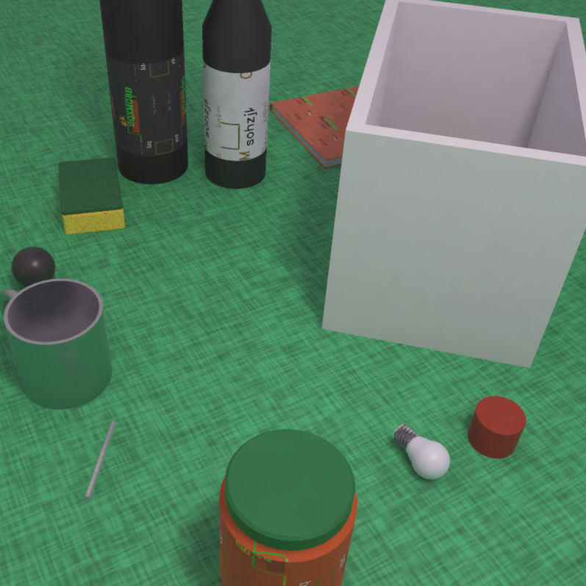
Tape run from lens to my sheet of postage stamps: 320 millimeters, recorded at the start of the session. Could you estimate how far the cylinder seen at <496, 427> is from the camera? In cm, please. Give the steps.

Actual size: about 4.0 cm
Edge pixels: (472, 417), (520, 436)
Apparent size = sqrt((520 - 472)^2 + (436 - 417)^2) = 52 px
Focal length: about 750 px
Depth = focal length * actual size / apparent size = 750 * 4.0 / 52 = 57.7 cm
